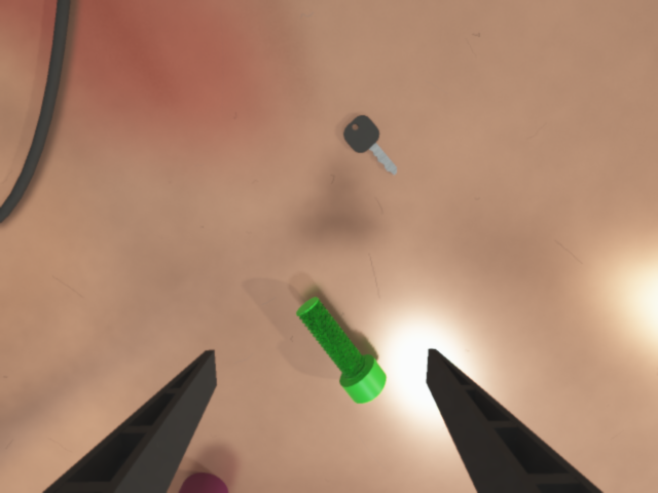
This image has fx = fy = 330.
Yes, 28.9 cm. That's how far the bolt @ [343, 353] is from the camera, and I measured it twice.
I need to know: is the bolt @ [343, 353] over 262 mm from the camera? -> yes
